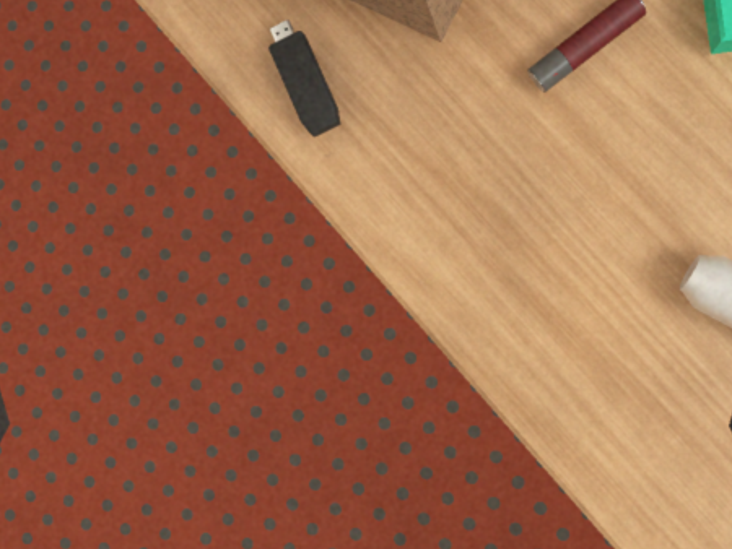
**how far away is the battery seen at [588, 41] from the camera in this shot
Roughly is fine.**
28 cm

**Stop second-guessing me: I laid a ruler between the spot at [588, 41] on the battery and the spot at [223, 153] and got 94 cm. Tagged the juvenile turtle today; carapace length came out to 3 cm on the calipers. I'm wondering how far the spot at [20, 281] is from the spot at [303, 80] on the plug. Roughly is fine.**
105 cm

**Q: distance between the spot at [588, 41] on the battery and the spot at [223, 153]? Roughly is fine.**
94 cm

